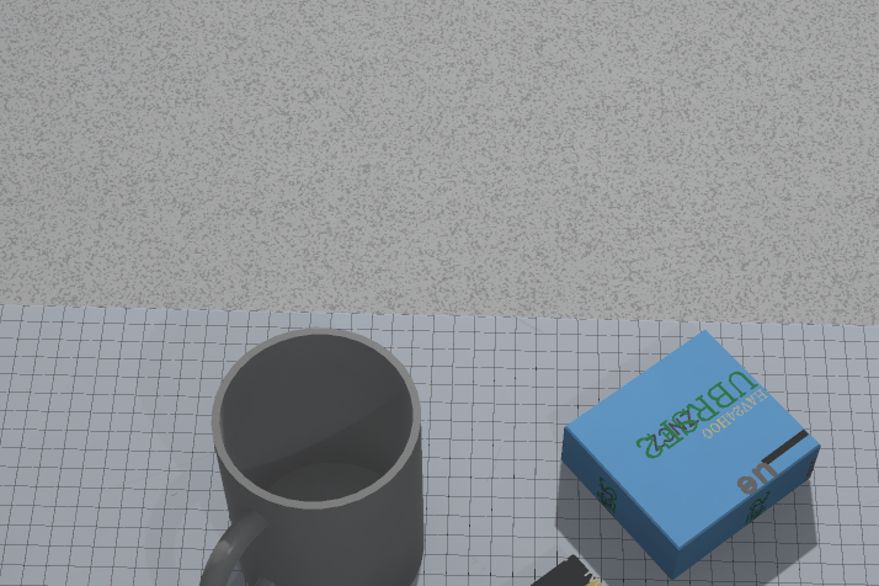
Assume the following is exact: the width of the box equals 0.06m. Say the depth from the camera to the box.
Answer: 0.575m.
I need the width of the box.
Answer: 0.06m.
